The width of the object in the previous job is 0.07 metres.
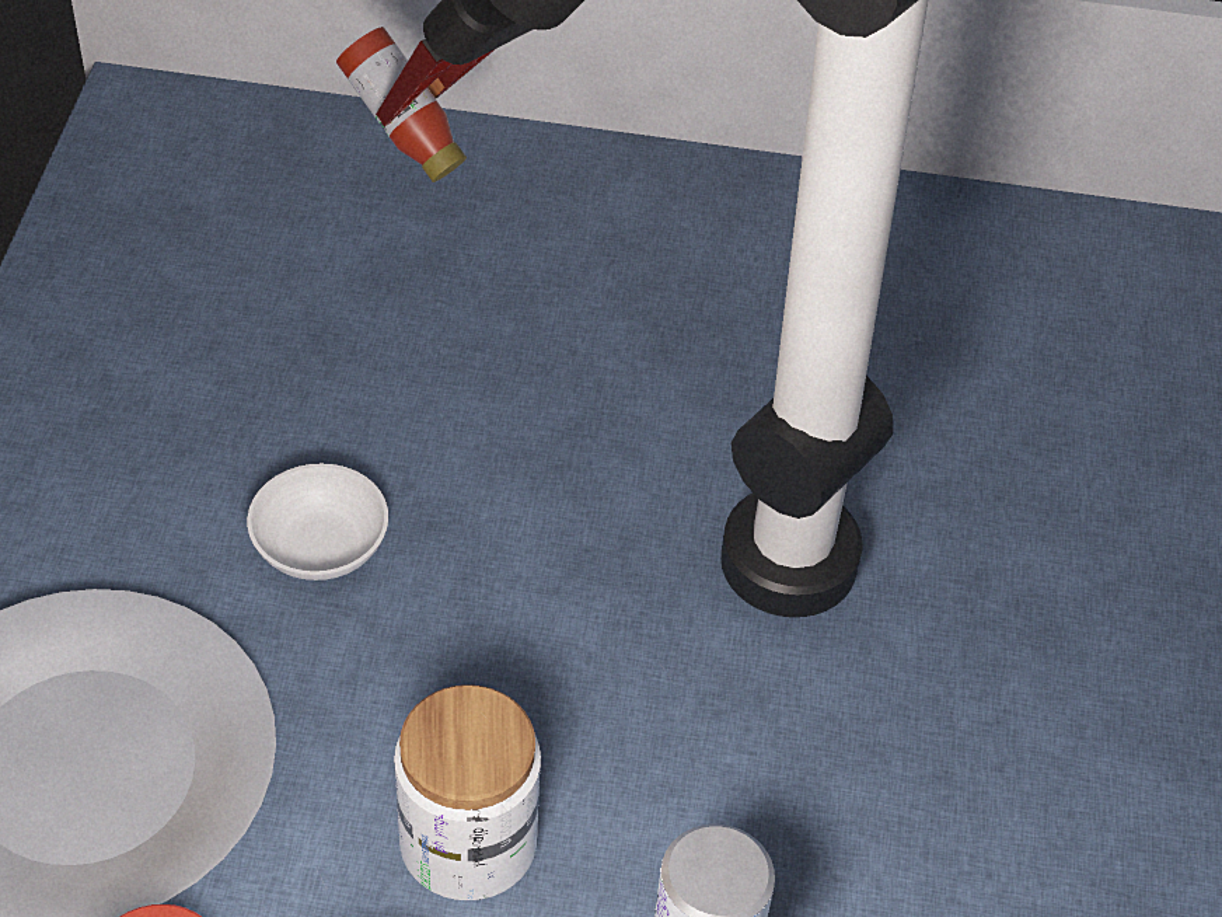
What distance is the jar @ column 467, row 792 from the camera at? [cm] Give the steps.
Real size ≈ 8.5 cm
Edge pixels: (397, 792), (538, 792)
Size in the image = 538 − 397 = 141 px
Focal length ≈ 2140 px
Distance = focal length × real size / size in the image = 2140 × 8.5 / 141 = 129.0 cm
